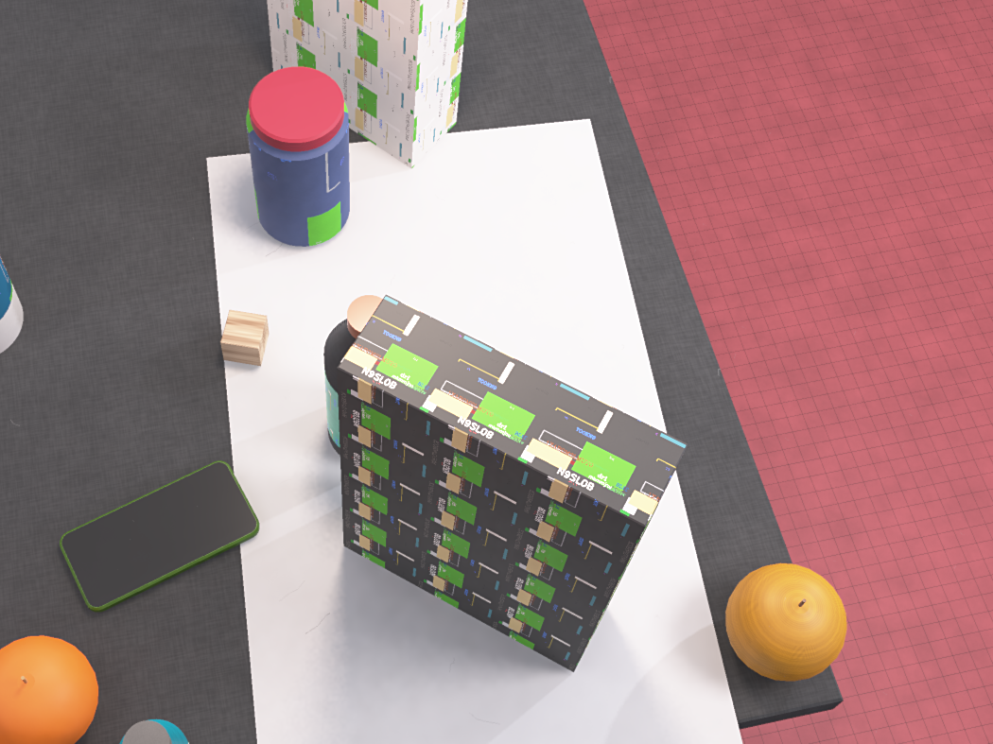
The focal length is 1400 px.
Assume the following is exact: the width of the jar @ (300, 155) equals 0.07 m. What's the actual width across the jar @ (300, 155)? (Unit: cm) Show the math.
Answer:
True span = 7.0 cm, as given
So the width is 7.0 cm.
